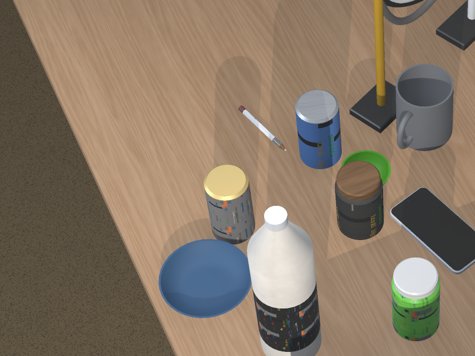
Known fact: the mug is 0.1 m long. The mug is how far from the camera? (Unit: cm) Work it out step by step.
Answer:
Real size = 10.0 cm (given)
Opposite edges: (424, 64), (424, 150)
Size in pixels = 150 - 64 = 86 px
Focal length: about 1600 px
Distance from the camera = focal length * real size / size in pixels = 1600 * 10.0 / 86 = 186.0 cm
